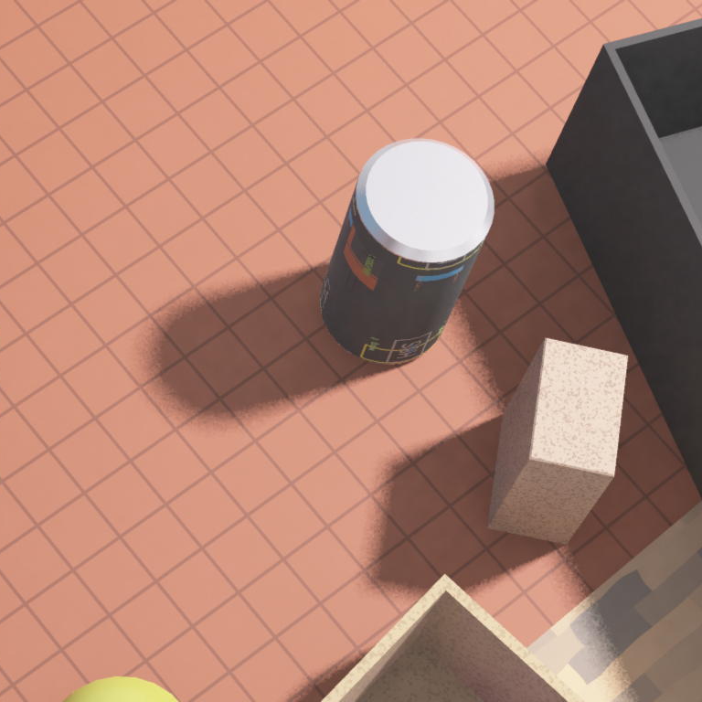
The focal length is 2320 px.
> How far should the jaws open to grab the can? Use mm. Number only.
64
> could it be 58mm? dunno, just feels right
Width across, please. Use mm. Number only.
64
